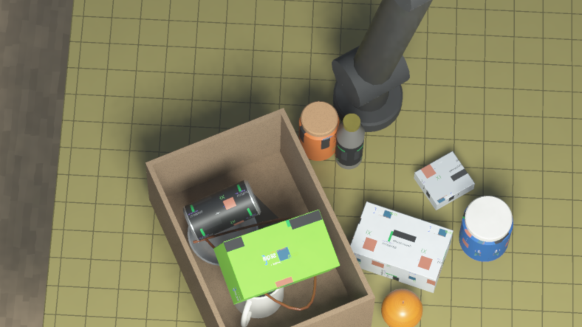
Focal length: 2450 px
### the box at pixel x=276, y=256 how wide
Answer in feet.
Approx. 0.3 ft.

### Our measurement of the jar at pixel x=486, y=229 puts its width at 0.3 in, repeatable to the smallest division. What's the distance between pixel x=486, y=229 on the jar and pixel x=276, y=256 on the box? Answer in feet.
Approx. 1.2 ft.

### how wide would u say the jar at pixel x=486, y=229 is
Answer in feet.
Roughly 0.3 ft. The 0.3 in figure must have the wrong number or unit.

